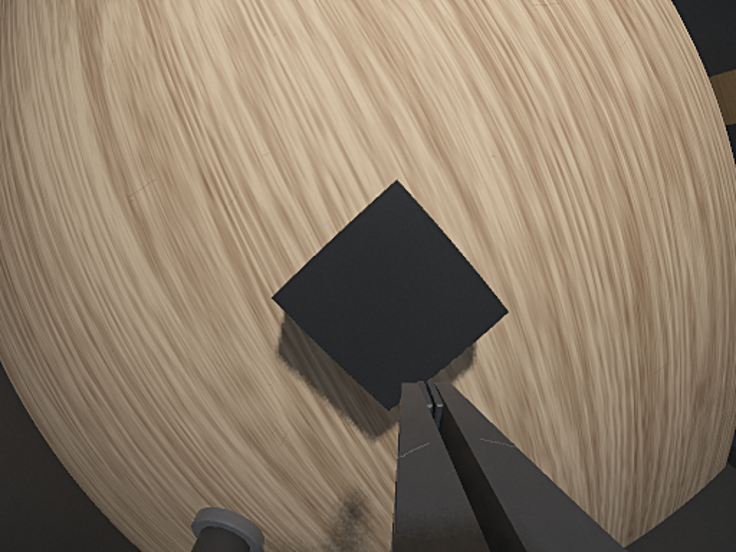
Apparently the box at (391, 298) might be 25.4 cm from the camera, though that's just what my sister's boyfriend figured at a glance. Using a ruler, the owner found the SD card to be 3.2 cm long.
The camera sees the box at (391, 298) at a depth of 20.1 cm.
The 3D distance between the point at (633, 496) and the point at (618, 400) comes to 22 cm.
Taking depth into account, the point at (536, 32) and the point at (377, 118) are 16.3 cm apart.
